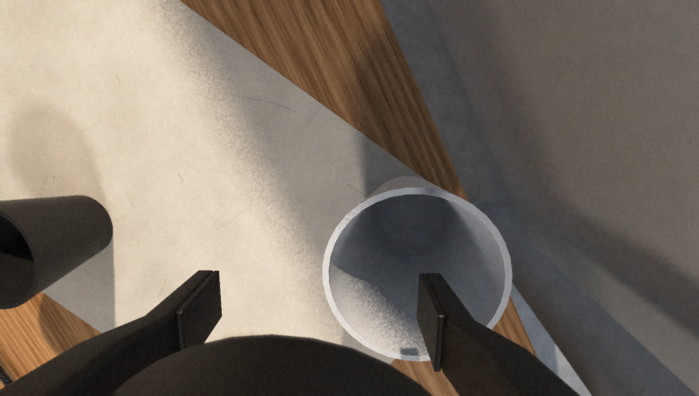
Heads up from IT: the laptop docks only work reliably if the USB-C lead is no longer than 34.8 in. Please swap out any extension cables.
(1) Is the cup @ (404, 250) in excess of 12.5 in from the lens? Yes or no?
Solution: No
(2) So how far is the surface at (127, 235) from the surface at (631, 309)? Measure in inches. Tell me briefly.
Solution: Looks like 30.6 in.
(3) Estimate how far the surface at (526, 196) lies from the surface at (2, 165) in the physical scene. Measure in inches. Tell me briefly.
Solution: Estimated: 41 in.
